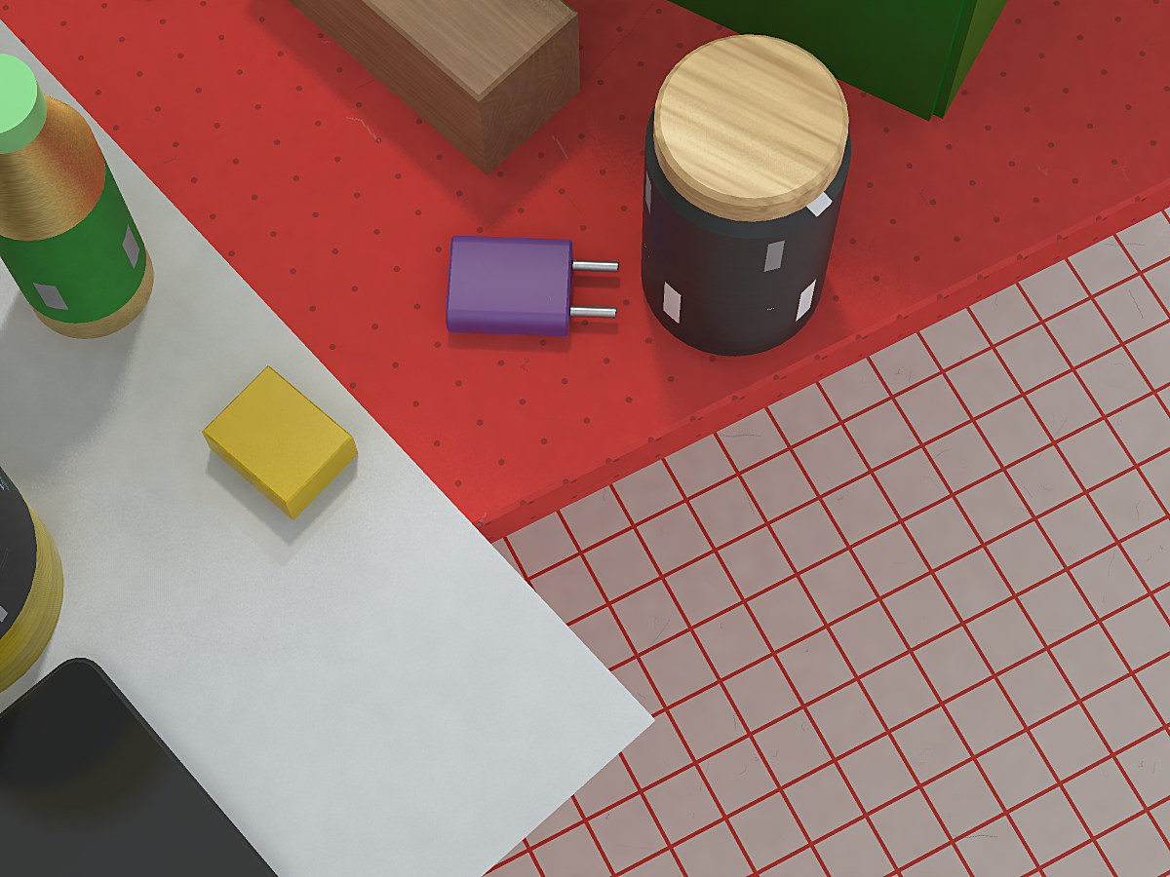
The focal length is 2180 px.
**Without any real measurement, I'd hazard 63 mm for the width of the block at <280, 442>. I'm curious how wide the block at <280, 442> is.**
Around 46 mm.

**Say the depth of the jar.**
Around 703 mm.

